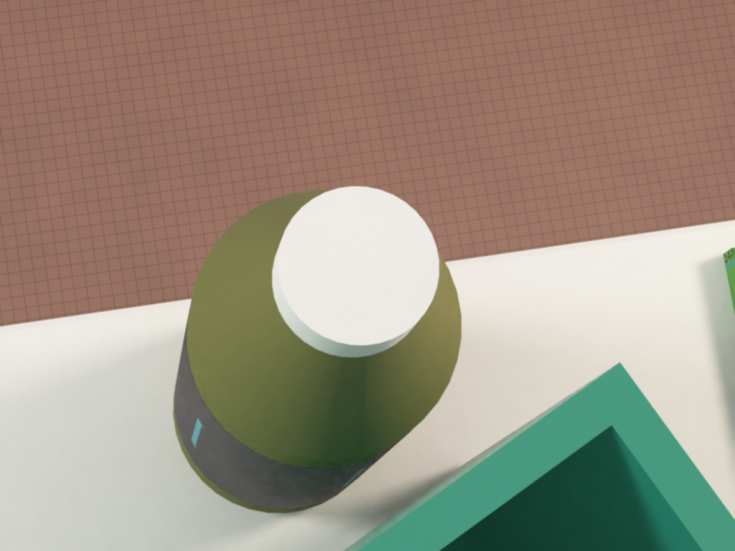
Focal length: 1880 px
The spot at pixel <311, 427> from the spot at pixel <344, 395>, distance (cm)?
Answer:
1.4 centimetres.
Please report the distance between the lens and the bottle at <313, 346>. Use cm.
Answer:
35.3 centimetres.
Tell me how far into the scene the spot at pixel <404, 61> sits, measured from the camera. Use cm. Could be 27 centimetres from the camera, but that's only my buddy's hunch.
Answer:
130.9 centimetres.
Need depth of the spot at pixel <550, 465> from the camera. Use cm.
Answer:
35.4 centimetres.
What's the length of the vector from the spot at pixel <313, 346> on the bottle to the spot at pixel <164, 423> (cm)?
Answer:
17.2 centimetres.
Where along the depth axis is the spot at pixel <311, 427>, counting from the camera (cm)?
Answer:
38.3 centimetres.
